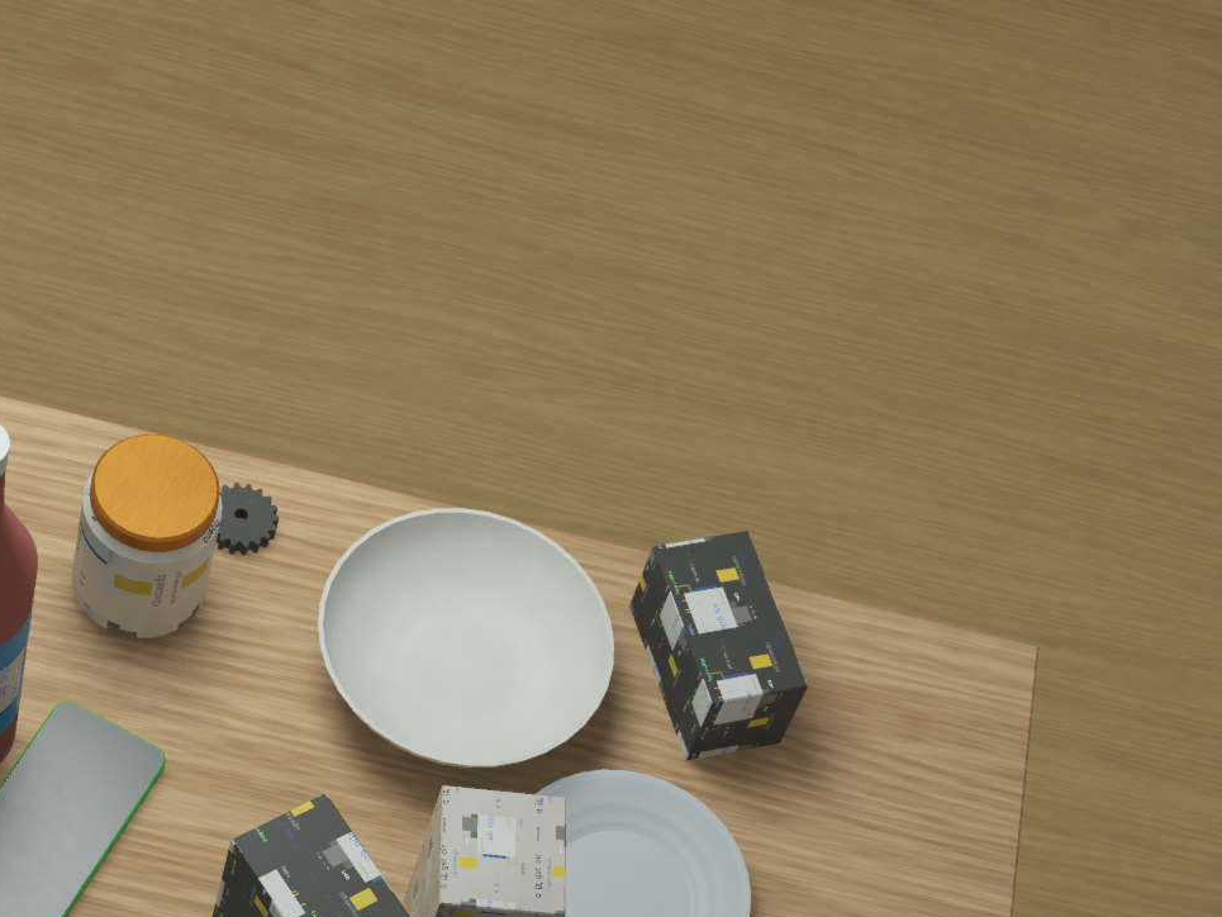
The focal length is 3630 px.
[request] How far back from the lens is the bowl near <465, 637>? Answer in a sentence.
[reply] The bowl near <465, 637> sits about 2.24 m away.
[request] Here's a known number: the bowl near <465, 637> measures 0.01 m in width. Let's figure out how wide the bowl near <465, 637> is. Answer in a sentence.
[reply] About 0.18 m, going by the photo. Is 0.01 m a typo?
